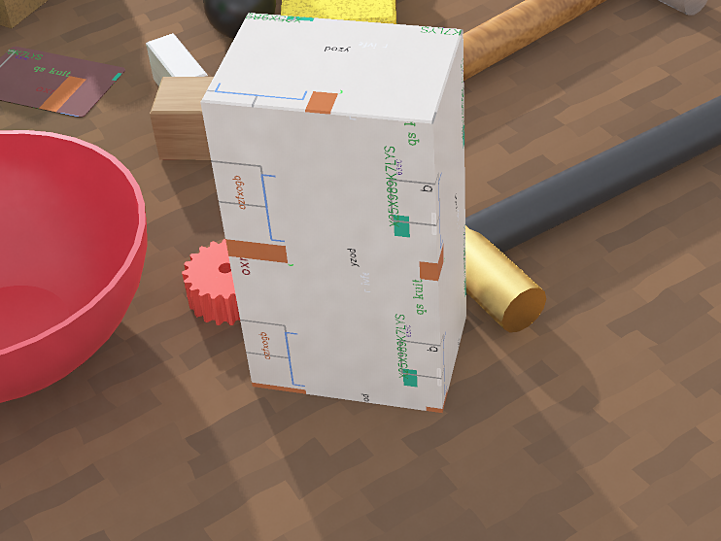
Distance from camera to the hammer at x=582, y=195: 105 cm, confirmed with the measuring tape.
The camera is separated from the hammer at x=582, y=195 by 105 cm.
